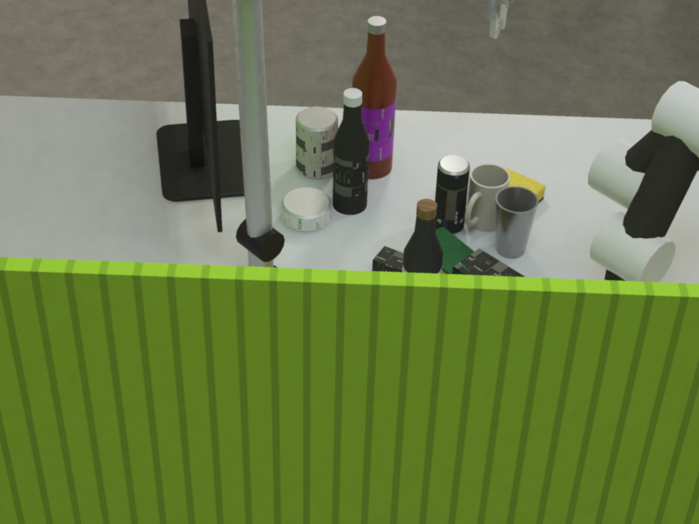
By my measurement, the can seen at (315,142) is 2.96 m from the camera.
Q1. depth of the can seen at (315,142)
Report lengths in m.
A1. 2.96 m

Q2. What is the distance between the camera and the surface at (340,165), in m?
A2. about 2.86 m

